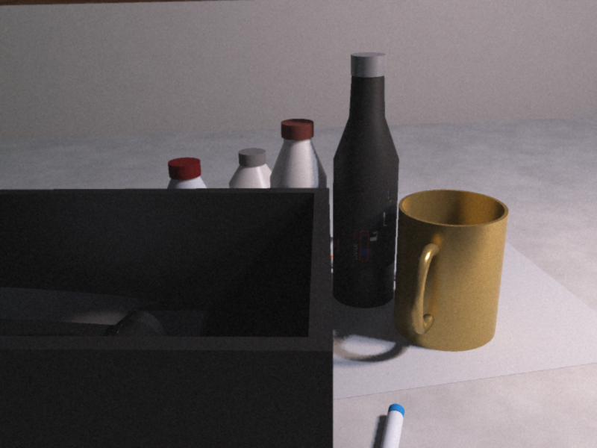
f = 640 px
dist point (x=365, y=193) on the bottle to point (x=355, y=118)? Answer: Roughly 0.066 m.
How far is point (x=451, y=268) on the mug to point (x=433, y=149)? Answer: Roughly 0.652 m.
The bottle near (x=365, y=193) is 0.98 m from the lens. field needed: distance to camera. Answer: 0.98 m.
